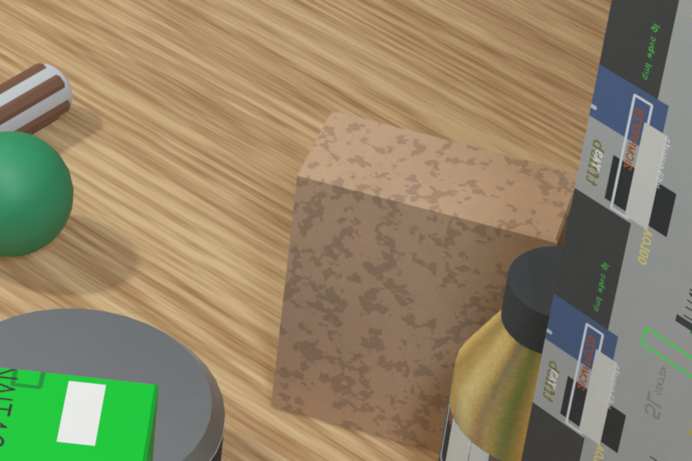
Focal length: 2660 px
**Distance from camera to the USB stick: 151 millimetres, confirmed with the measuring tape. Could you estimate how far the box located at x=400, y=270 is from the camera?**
Around 758 millimetres

